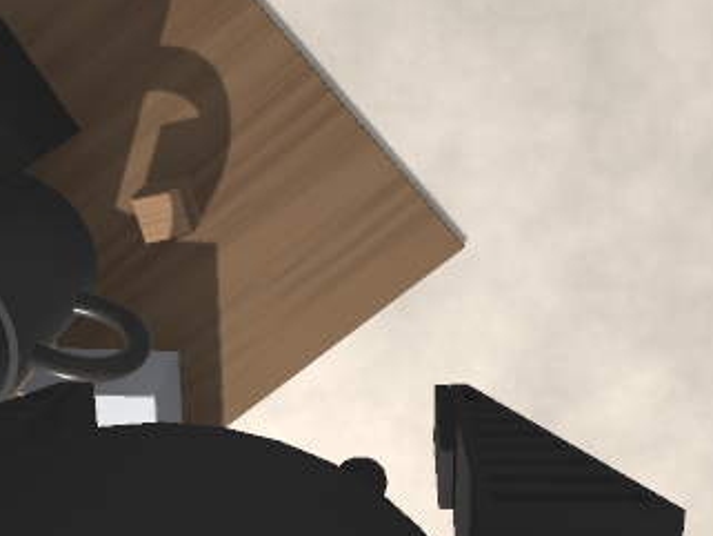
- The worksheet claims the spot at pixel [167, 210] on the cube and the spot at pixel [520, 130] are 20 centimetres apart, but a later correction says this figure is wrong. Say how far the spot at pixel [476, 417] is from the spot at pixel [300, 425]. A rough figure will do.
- 31 centimetres
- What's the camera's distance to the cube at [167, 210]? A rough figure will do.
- 37 centimetres
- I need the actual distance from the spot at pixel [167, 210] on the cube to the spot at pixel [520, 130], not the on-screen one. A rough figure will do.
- 15 centimetres
